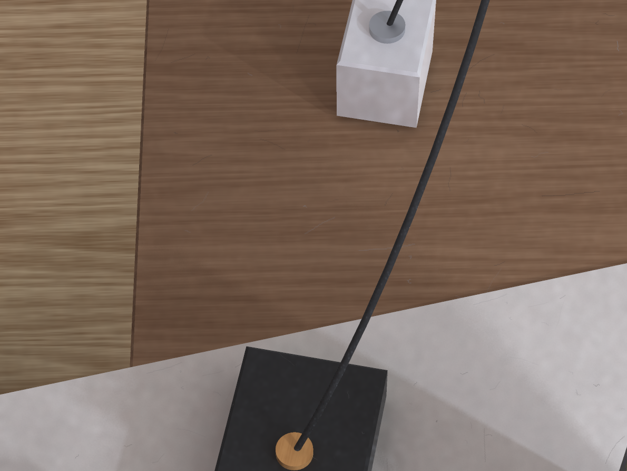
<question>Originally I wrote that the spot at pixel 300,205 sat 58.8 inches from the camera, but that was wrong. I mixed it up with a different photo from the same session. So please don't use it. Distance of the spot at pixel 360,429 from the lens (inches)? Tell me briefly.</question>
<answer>Around 37.1 inches.</answer>
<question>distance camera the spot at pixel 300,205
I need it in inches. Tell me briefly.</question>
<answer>The depth is 42.2 inches.</answer>
